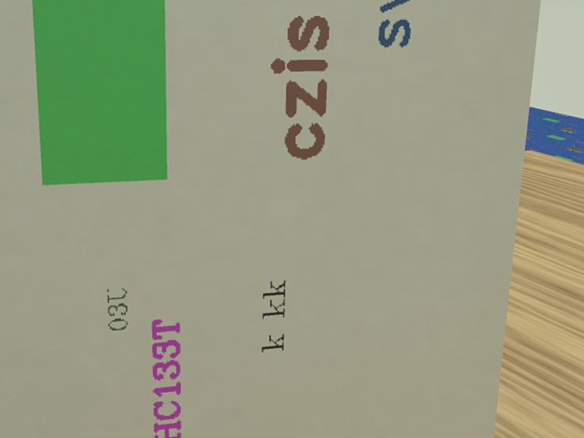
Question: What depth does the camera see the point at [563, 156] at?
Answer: Roughly 445.2 centimetres.

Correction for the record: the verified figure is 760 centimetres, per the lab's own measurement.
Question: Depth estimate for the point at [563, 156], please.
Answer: 760 centimetres.

